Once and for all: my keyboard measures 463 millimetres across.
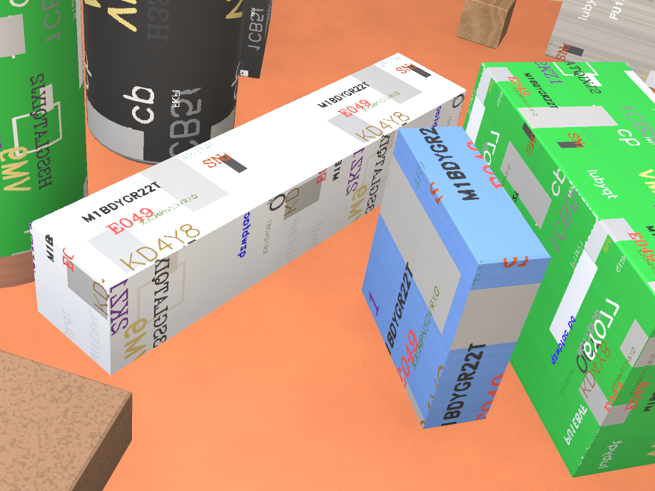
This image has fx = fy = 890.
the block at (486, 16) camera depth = 516 millimetres.
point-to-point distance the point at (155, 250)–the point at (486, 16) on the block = 303 millimetres.
